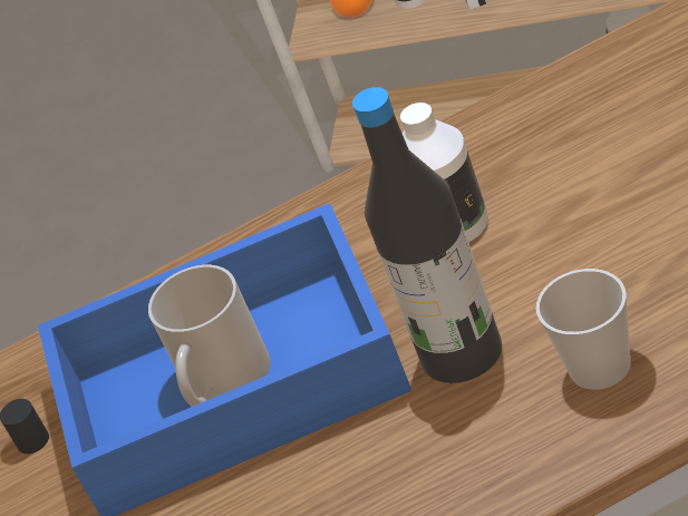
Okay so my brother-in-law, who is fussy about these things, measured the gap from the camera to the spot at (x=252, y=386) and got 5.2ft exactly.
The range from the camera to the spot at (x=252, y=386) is 5.2ft.
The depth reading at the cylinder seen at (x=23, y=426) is 5.5ft.
